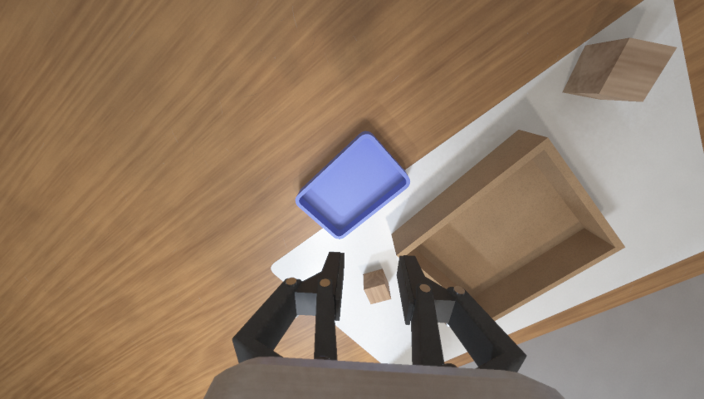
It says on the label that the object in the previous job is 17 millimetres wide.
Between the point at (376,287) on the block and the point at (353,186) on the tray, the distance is 120 millimetres.
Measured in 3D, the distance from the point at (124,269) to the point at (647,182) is 597 millimetres.
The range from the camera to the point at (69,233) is 281 millimetres.
